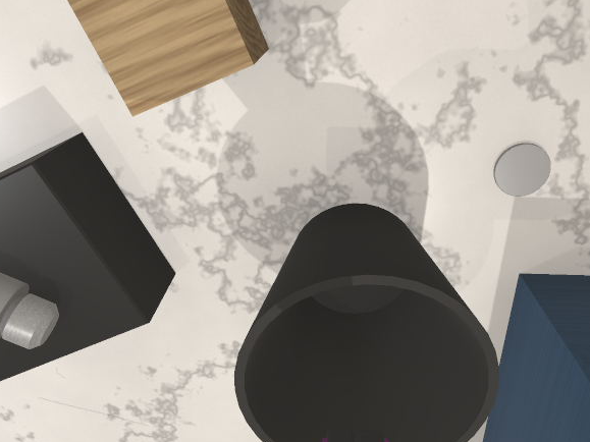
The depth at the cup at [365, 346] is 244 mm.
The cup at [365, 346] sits 244 mm from the camera.
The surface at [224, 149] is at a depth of 236 mm.
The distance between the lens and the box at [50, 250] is 213 mm.
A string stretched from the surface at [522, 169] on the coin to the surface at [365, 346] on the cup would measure 110 mm.
